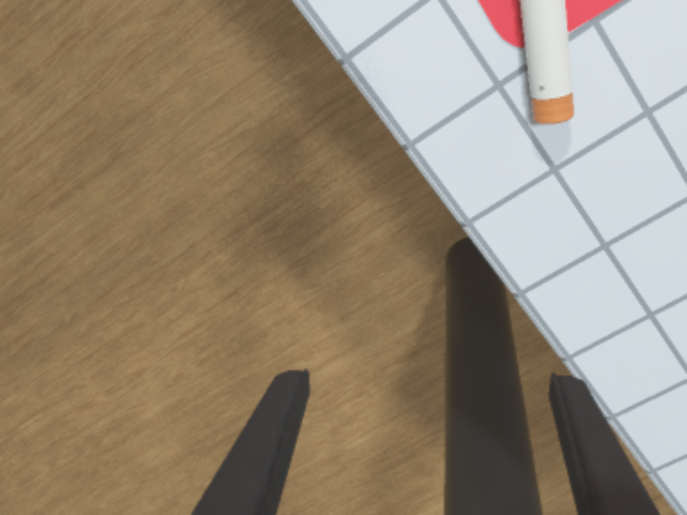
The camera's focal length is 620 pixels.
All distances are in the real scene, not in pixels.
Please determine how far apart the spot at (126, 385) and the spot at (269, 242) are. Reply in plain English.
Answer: About 0.418m.
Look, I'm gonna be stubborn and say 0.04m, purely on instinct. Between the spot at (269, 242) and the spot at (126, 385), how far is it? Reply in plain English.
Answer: The distance is about 0.418m.
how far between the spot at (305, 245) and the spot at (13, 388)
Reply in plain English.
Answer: I'd say 0.643m.
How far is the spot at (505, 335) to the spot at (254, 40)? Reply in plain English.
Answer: Just about 0.534m.
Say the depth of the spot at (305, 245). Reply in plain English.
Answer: I'd estimate 1.027m.
